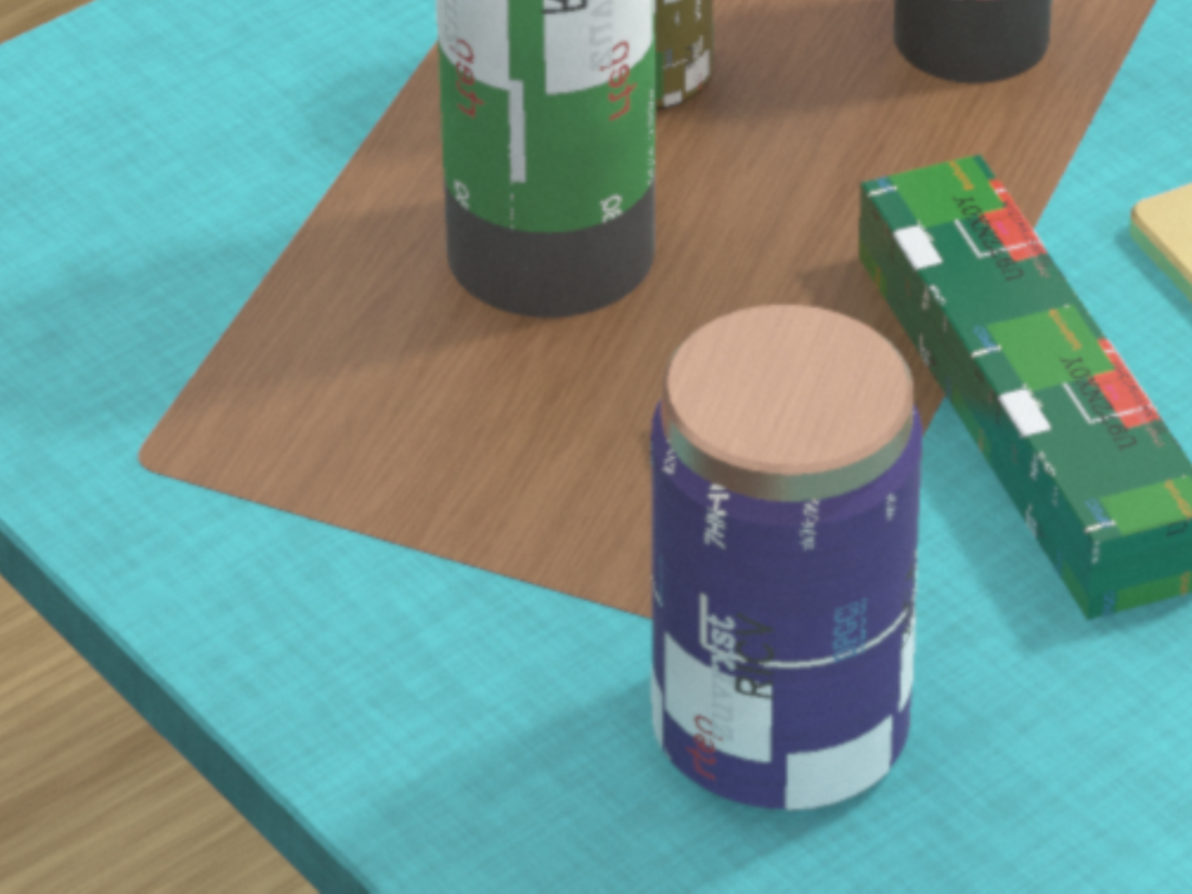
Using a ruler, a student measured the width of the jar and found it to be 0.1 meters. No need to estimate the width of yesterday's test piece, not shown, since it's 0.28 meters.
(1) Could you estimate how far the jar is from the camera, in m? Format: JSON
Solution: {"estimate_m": 1.7}
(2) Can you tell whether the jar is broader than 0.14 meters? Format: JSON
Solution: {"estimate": false}
